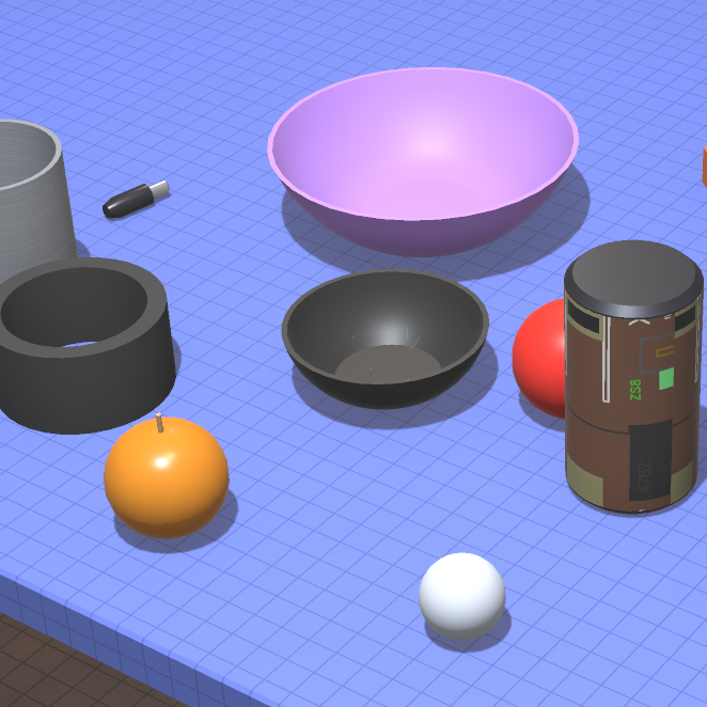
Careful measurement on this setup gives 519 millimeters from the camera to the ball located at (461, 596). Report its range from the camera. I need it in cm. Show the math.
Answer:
Depth ≈ 51.9 cm, as given
No estimate is needed, so the answer is 51.9 cm.
